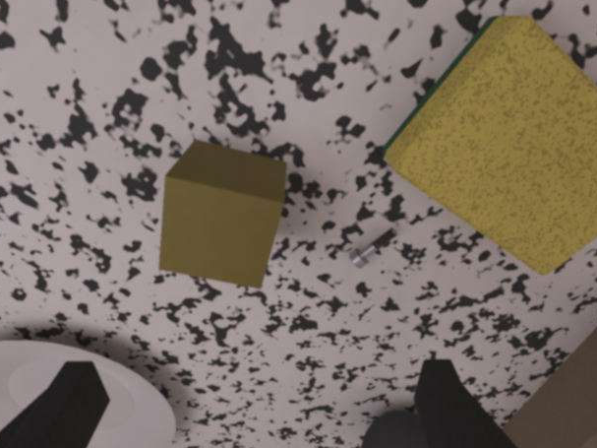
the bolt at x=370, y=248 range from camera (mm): 200
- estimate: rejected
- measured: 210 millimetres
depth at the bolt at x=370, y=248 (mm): 210
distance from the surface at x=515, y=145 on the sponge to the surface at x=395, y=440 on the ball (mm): 231
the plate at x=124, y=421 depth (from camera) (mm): 309
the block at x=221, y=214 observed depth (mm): 150
